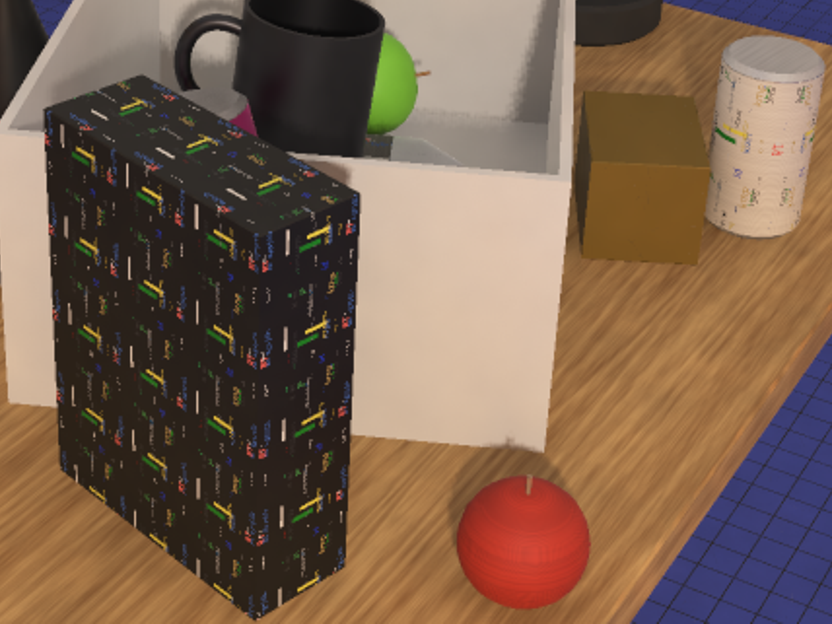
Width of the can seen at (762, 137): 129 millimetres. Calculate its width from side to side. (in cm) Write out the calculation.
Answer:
Actual size = 12.9 cm, as given
So the width is 12.9 cm.
